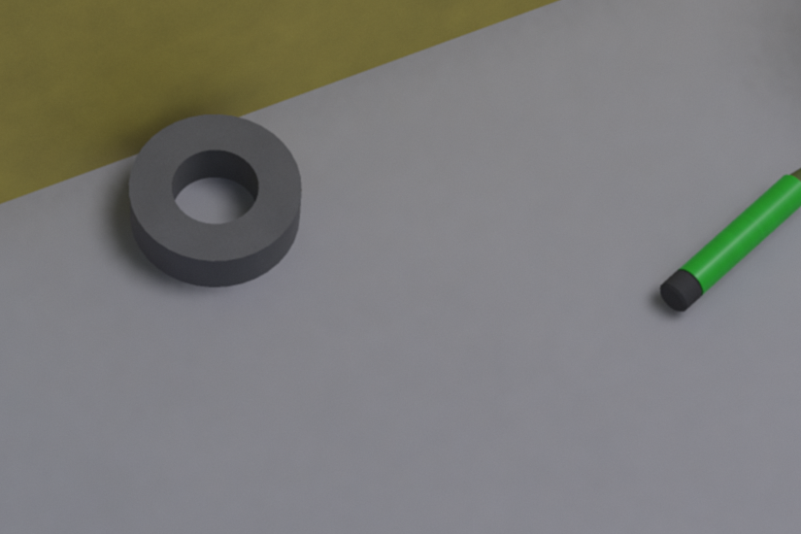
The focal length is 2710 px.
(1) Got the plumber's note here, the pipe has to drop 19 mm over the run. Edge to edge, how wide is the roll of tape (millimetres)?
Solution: 62
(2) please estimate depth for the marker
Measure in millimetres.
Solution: 992
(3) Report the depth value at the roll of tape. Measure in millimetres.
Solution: 980
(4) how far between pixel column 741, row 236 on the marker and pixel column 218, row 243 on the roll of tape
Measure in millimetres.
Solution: 191
